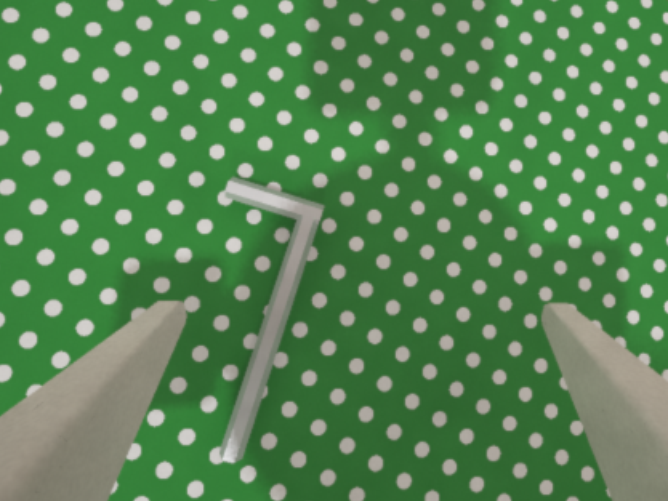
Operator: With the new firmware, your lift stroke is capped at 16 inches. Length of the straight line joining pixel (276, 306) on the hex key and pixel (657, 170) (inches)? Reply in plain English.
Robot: About 4.9 inches, straight-line.
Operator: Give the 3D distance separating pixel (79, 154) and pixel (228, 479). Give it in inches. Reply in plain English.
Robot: I'd say 3.7 inches.
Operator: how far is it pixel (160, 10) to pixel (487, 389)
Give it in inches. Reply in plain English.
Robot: Straight line: 5.5 inches.
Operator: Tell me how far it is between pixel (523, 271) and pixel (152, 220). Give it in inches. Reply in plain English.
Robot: Somewhere around 4.1 inches.
